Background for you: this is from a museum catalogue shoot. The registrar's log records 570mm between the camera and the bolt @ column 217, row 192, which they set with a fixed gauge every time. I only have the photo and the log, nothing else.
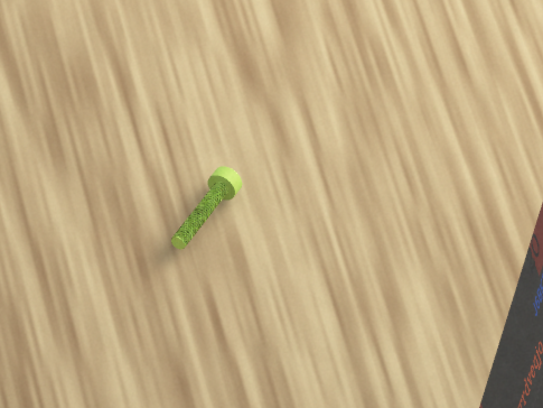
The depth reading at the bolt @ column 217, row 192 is 570mm.
